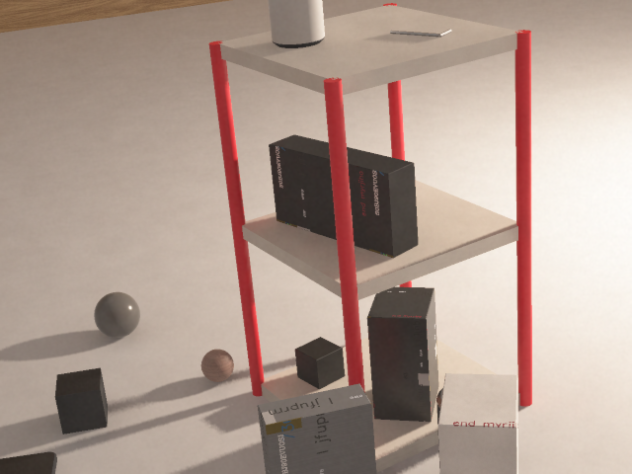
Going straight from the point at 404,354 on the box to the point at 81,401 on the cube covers 37.4 centimetres.
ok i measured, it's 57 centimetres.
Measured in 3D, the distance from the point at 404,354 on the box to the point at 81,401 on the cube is 57 centimetres.
